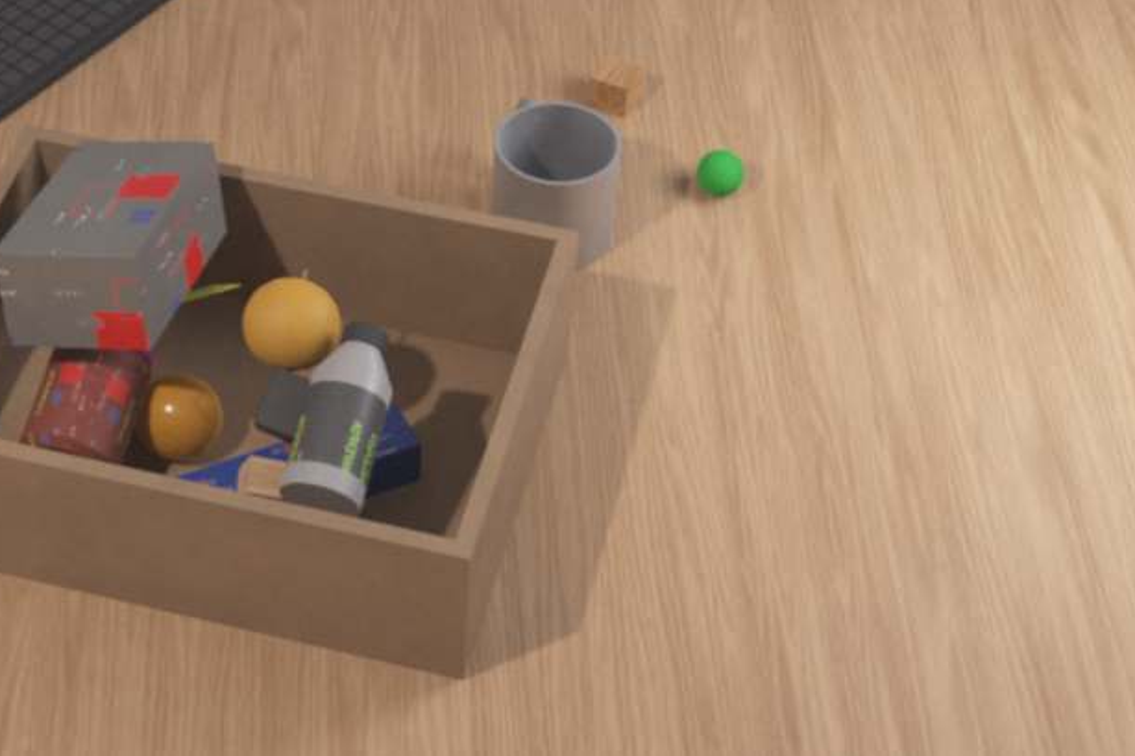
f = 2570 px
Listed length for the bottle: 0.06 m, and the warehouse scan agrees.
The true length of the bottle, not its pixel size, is 0.06 m.
